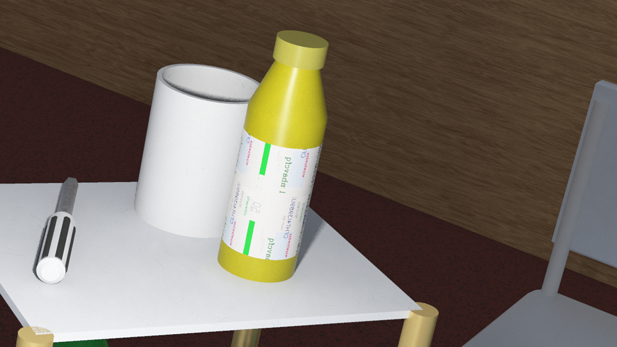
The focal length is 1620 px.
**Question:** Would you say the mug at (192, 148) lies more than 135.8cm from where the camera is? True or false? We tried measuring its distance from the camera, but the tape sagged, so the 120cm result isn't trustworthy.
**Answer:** false

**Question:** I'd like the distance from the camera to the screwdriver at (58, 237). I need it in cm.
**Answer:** 91.5

